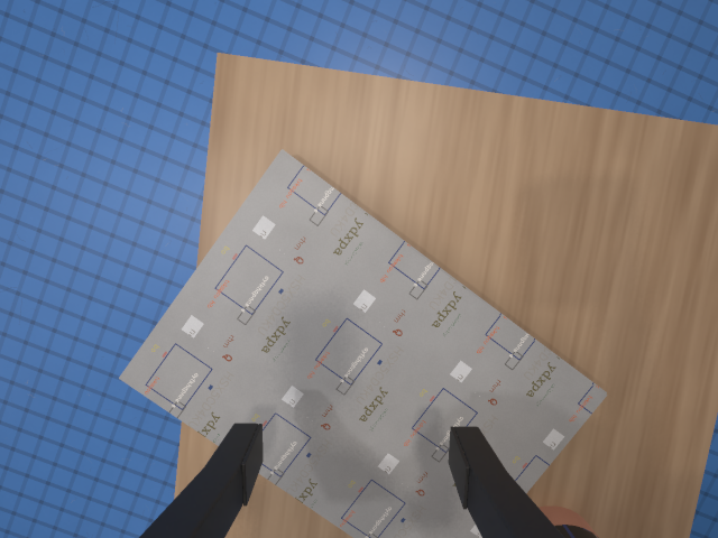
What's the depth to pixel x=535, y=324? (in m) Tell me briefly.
The distance from the camera to pixel x=535, y=324 is 0.223 meters.

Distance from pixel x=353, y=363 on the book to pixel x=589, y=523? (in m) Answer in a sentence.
In the real scene, pixel x=353, y=363 on the book and pixel x=589, y=523 are separated by 0.166 meters, point to point.

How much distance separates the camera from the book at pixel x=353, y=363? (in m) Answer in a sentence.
Measured from the camera, the book at pixel x=353, y=363 is 0.205 meters away.

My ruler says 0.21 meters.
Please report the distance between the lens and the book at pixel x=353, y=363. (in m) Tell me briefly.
The depth of the book at pixel x=353, y=363 is 0.21 meters.

